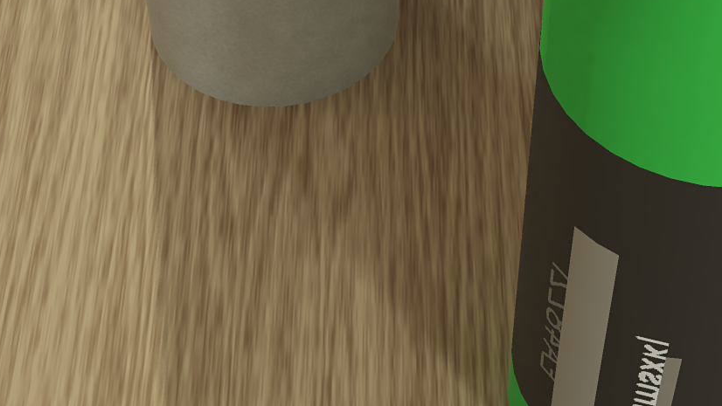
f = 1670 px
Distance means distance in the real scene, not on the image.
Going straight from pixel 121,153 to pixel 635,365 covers 15 centimeters.
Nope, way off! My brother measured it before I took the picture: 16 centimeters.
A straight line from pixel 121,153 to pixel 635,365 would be 16 centimeters long.
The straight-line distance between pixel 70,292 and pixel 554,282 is 13 centimeters.
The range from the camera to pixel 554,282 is 31 centimeters.
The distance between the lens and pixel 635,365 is 31 centimeters.
